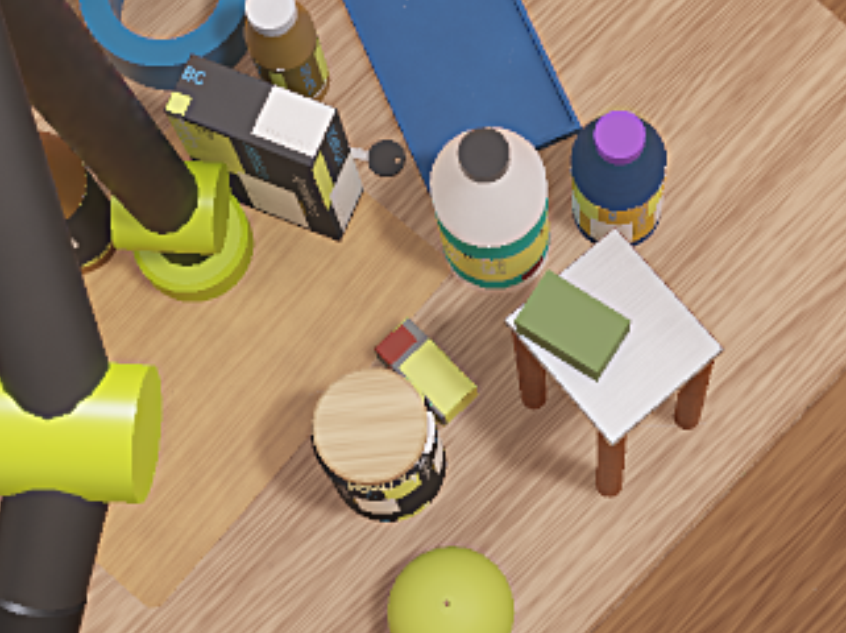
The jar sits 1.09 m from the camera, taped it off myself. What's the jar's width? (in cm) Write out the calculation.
Depth: about 109.0 cm (as stated)
Edge pixels: (321, 464), (436, 425)
Apparent size = sqrt((436 - 321)^2 + (464 - 425)^2) = 121 px
Focal length: about 2230 px
Physical size = depth * apparent size / focal length = 109.0 * 121 / 2230 = 5.9 cm
